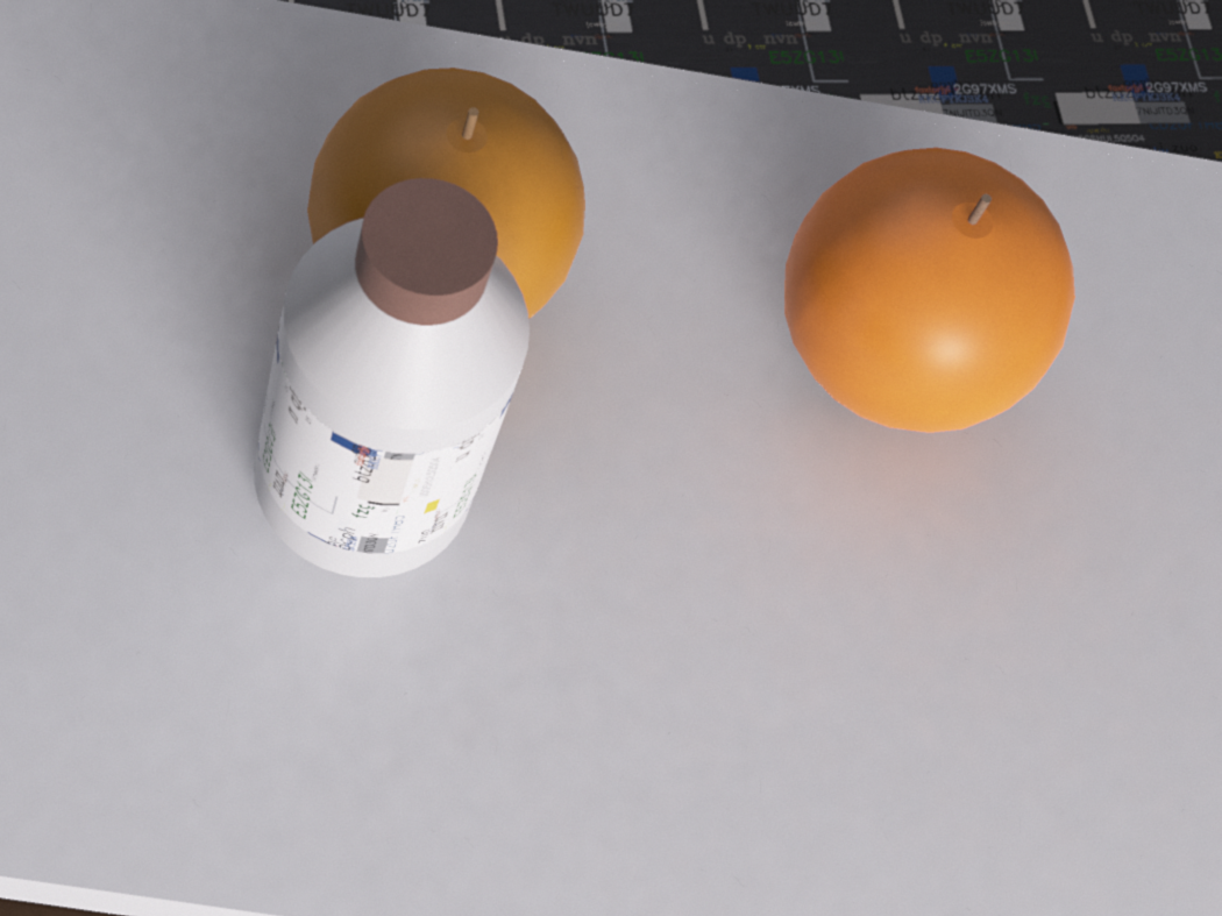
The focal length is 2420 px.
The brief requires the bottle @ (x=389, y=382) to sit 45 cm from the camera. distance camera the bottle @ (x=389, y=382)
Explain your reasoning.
Real span ~ 5.5 cm
Edges: (277, 339), (504, 414)
Span in the image = sqrt((504 - 277)**2 + (414 - 339)**2) = 239 px
Depth = focal length * real span / span in the image = 2420 * 5.5 / 239 = 55.7 cm
